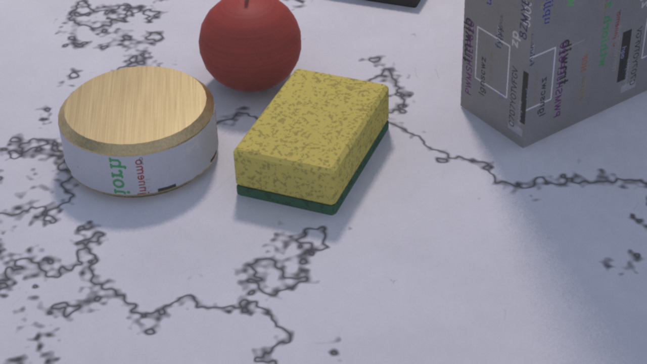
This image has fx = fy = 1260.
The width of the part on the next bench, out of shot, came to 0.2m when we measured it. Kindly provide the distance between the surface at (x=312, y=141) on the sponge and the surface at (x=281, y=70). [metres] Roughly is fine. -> 0.09m
